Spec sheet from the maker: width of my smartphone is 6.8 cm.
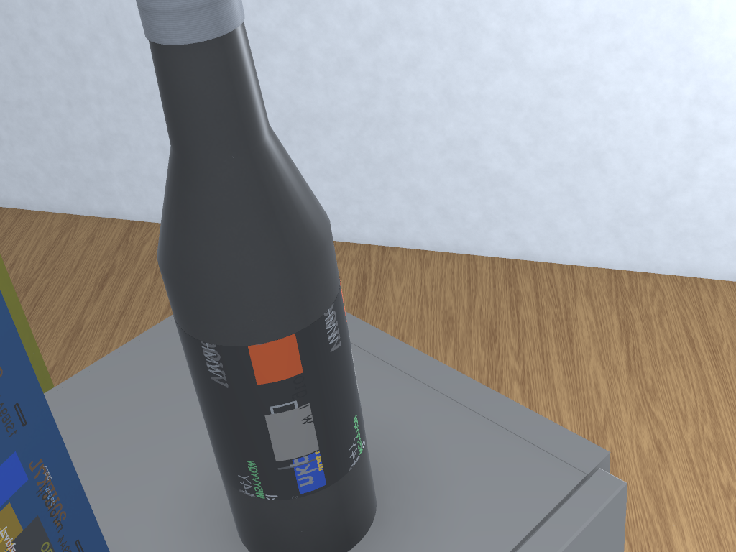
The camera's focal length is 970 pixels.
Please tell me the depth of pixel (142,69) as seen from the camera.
Roughly 334.6 cm
